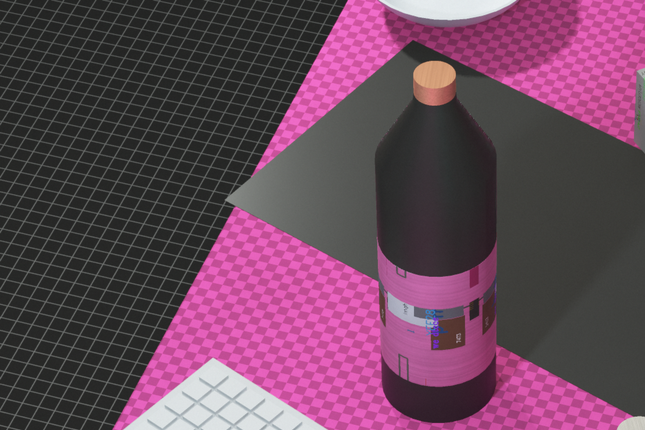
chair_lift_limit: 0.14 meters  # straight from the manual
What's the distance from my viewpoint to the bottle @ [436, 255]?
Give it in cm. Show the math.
Physical size ≈ 8.7 cm
Endpoints: (377, 241), (496, 241)
Size in pixels = 496 - 377 = 119 px
Focal length ≈ 3260 px
Depth = focal length × physical size / size in pixels = 3260 × 8.7 / 119 = 238.3 cm
